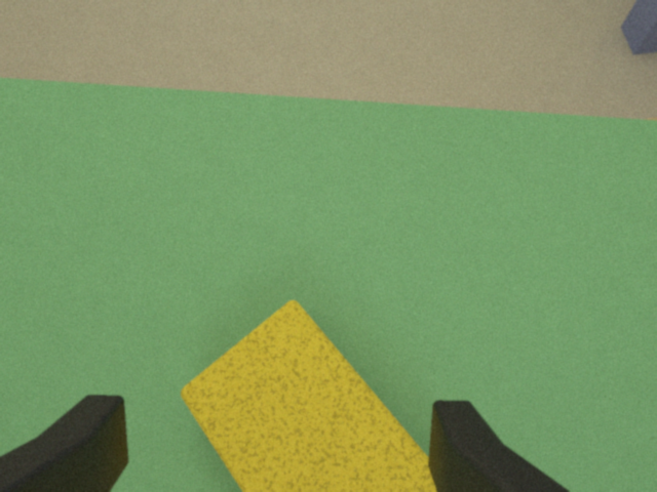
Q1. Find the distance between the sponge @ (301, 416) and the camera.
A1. 20.9 cm

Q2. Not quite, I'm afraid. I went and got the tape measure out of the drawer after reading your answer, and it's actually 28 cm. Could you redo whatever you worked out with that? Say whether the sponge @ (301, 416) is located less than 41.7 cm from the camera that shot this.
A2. Yes

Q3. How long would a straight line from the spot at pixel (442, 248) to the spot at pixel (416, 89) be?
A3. 164.2 cm

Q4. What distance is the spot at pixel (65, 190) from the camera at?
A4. 40.8 cm

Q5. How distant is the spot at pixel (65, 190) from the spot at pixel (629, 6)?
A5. 233.2 cm

